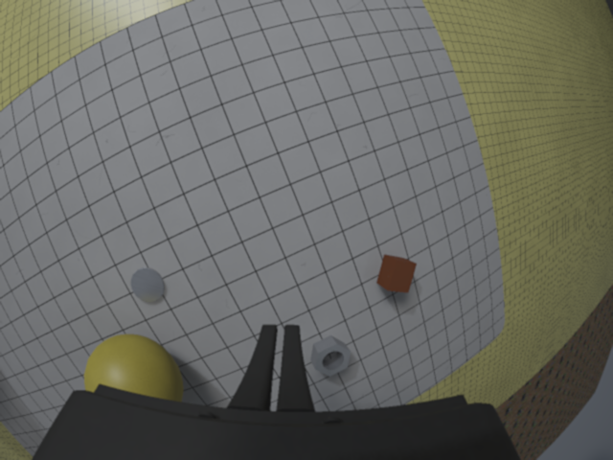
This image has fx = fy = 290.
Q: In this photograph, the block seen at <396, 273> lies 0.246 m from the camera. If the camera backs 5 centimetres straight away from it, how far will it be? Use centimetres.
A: 29.6 centimetres
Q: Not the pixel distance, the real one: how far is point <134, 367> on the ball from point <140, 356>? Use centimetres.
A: roughly 1 centimetre
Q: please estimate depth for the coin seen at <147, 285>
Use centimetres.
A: roughly 21.4 centimetres
